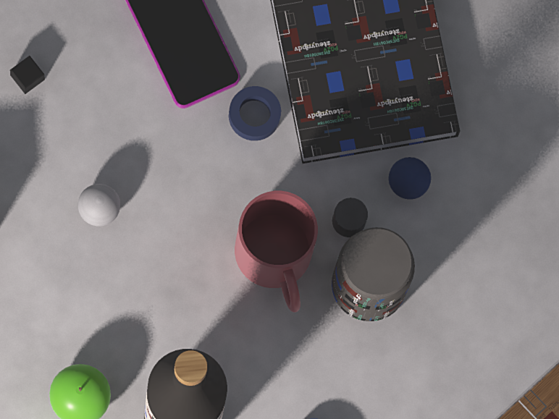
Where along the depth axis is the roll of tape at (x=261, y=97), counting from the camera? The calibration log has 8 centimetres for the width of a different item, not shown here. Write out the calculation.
Physical span ≈ 5.2 cm
Edge pixels: (229, 113), (280, 113)
Span in the image = 280 − 229 = 51 px
Focal length ≈ 3900 px
Distance from the camera = focal length × physical span ÷ span in the image = 3900 × 5.2 ÷ 51 = 397.6 cm
